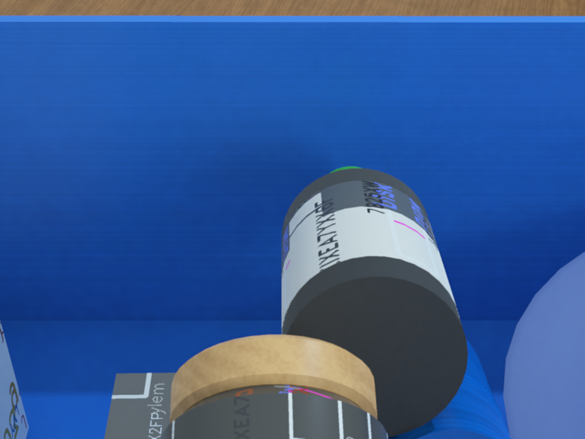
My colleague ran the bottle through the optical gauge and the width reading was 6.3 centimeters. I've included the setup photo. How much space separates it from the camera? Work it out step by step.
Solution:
Actual size = 6.3 cm (as stated)
Edges: (281, 329), (446, 277)
Size in the image = sqrt((446 - 281)^2 + (329 - 277)^2) = 173 px
Focal length: about 1090 px
Distance = focal length * actual size / size in the image = 1090 * 6.3 / 173 = 39.7 cm
